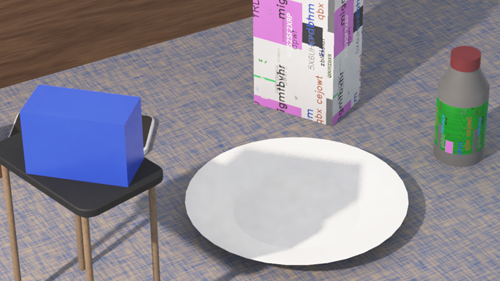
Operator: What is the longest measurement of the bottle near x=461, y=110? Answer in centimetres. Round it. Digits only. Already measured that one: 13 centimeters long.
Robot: 13
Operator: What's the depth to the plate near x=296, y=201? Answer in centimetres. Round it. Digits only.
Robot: 165
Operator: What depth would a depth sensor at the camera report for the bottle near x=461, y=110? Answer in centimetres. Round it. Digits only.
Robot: 167
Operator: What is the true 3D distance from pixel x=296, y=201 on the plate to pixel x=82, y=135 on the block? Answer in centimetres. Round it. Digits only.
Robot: 35
